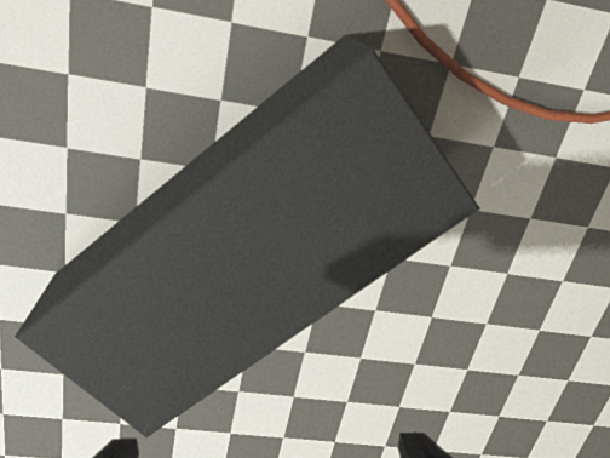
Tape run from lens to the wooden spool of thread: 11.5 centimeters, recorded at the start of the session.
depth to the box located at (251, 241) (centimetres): 15.1
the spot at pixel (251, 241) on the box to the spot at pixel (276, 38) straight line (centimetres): 6.7
